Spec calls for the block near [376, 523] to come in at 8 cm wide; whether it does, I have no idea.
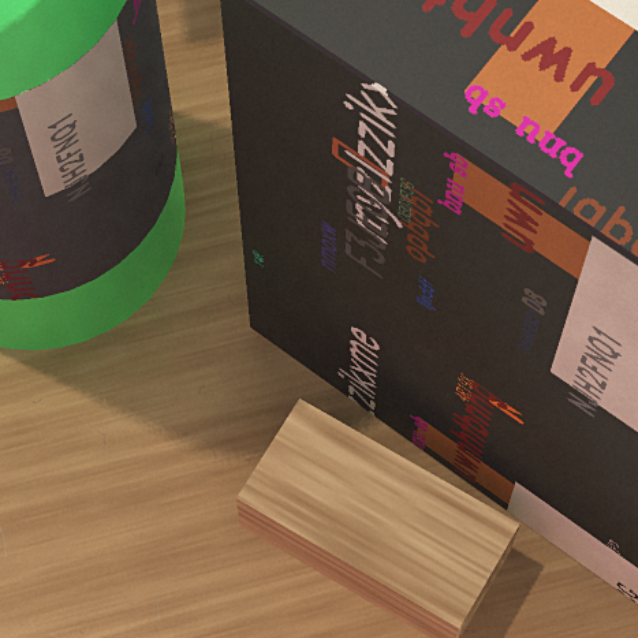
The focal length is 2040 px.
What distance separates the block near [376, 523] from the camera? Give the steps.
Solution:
Actual span ≈ 3.9 cm
Opposite edges: (338, 584), (409, 462)
Apparent span = √((409 - 338)² + (584 - 462)²) = 141 px
Distance = focal length × actual span / apparent span = 2040 × 3.9 / 141 = 56.4 cm
